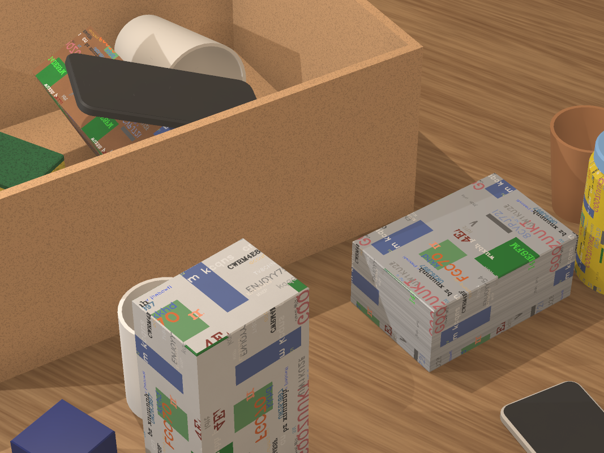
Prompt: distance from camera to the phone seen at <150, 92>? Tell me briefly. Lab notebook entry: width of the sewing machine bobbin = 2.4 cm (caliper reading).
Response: 127 cm, roughly.

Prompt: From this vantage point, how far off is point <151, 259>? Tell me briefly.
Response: That's 123 cm.

